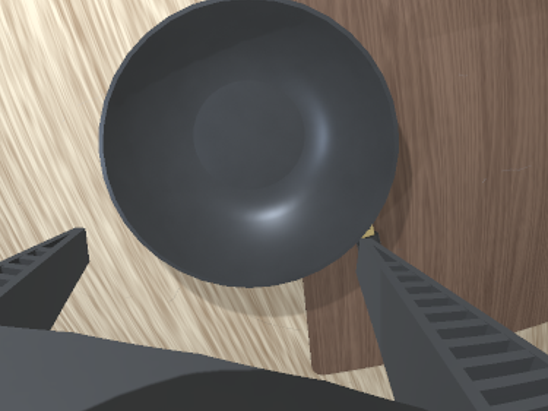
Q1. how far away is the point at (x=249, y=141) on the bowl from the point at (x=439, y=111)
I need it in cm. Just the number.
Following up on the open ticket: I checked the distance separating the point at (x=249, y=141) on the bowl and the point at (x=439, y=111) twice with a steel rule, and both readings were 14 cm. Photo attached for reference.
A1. 14

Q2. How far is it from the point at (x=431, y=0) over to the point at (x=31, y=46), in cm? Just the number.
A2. 29.2

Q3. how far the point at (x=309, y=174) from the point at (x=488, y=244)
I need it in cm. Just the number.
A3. 17

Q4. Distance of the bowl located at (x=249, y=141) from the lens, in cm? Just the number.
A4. 30

